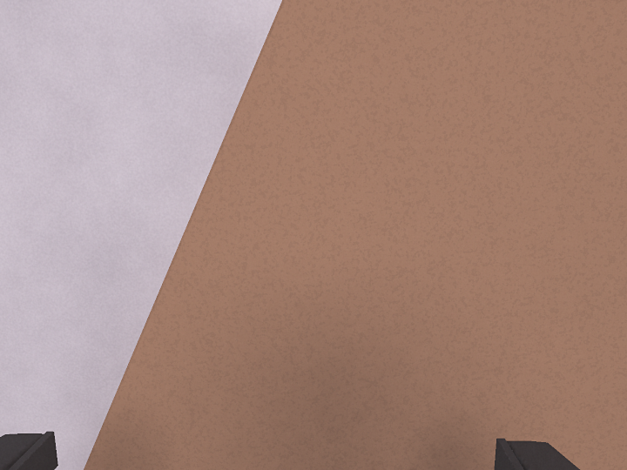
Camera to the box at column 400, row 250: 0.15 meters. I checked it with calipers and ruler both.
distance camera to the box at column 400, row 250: 0.15 meters
